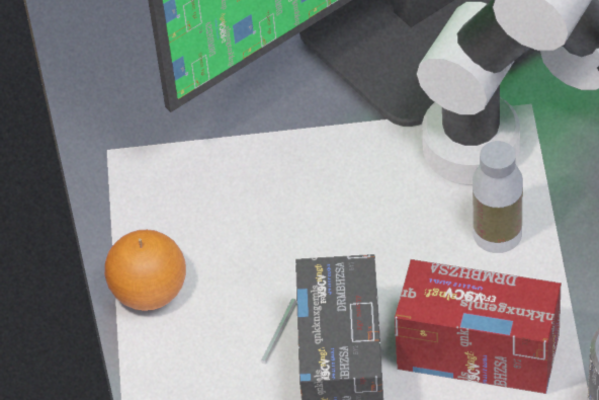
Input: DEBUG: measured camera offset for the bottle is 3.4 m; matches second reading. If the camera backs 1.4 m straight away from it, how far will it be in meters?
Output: 4.8 m
